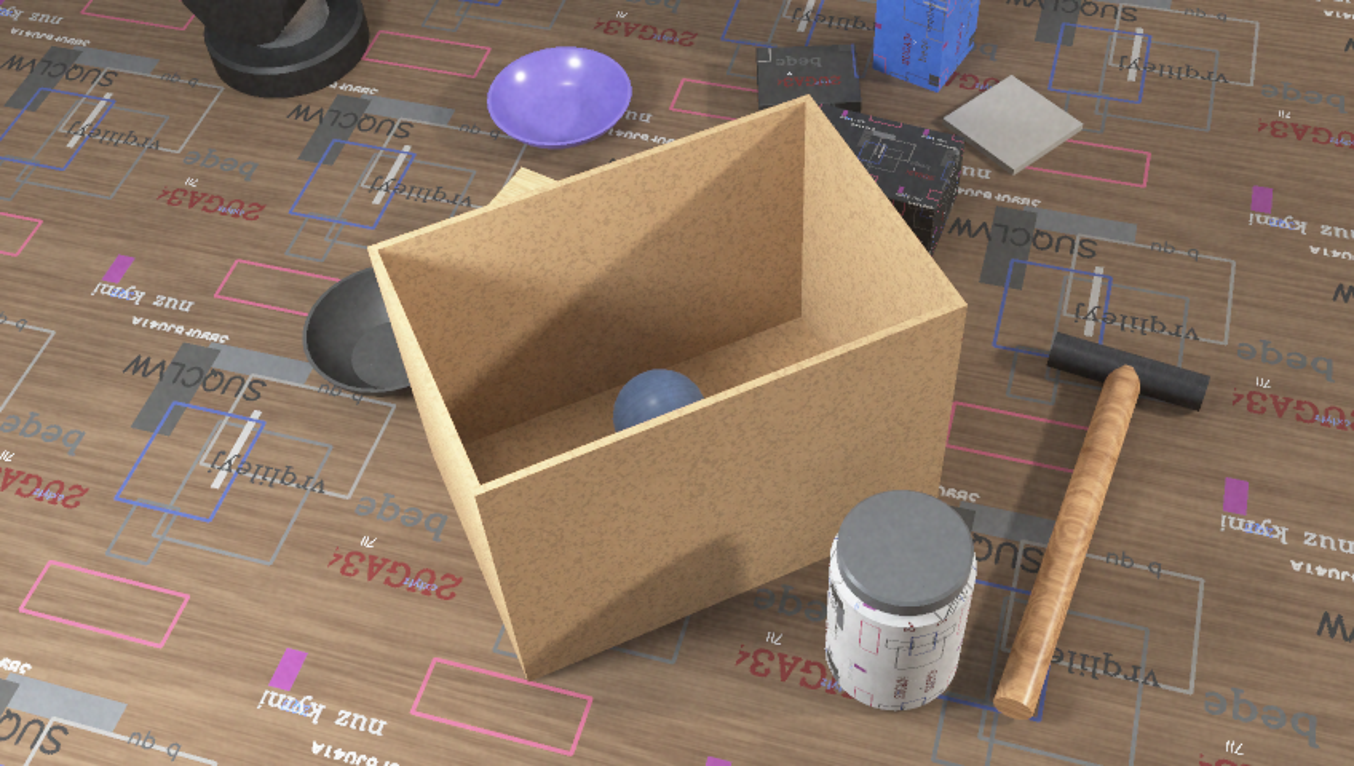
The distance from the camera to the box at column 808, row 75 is 1275 mm.
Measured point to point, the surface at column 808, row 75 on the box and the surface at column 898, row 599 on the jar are 574 mm apart.
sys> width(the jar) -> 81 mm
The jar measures 81 mm across.
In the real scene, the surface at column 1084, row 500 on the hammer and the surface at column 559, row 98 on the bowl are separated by 584 mm, point to point.
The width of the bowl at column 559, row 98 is 121 mm.
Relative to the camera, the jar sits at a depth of 851 mm.
